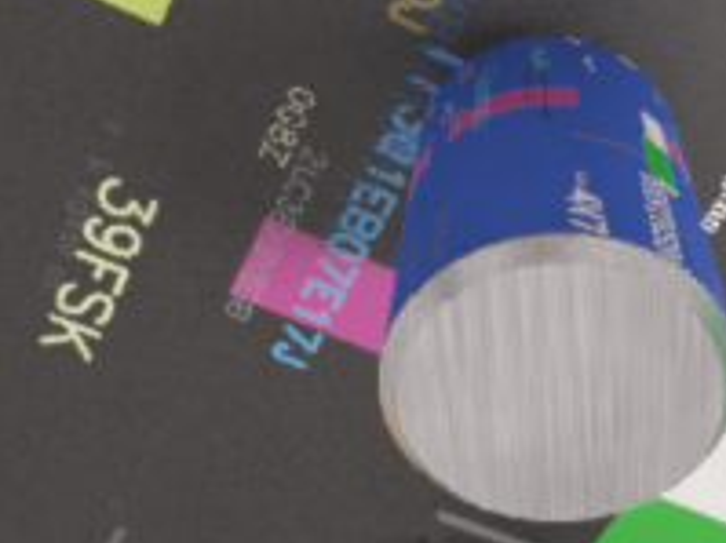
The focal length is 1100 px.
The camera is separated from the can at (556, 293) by 0.207 m.
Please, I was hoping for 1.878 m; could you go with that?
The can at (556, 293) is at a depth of 0.207 m.
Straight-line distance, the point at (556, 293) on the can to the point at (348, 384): 0.169 m.
